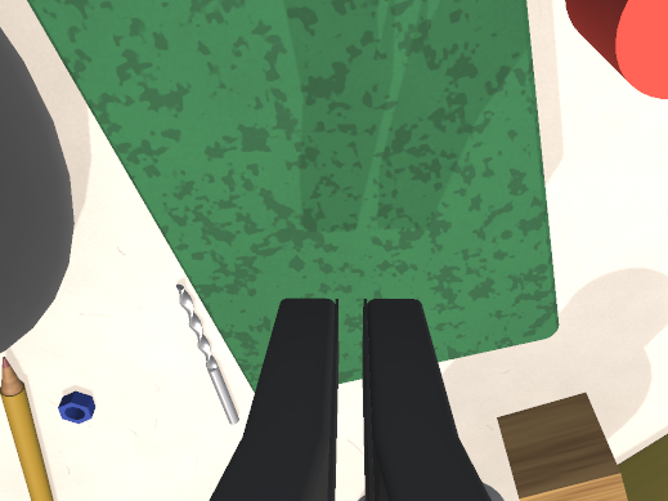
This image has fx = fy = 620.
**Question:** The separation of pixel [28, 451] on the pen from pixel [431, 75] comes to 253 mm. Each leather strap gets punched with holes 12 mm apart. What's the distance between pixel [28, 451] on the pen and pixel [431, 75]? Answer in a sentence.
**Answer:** A straight line from pixel [28, 451] on the pen to pixel [431, 75] would be 253 mm long.

